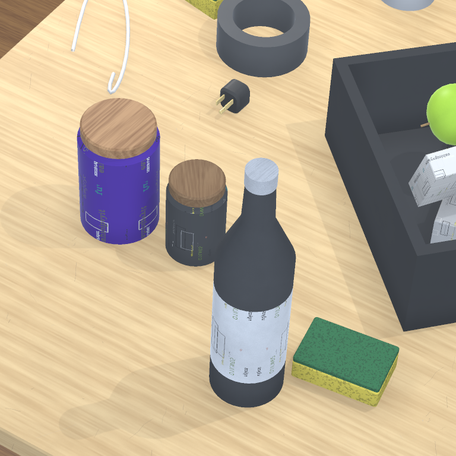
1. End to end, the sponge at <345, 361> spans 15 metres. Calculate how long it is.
Roughly 0.1 metres. The 15 metres figure must have the wrong number or unit.
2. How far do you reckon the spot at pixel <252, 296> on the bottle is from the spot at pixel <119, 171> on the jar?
0.25 metres
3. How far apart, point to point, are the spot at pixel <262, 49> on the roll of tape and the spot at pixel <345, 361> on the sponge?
0.46 metres
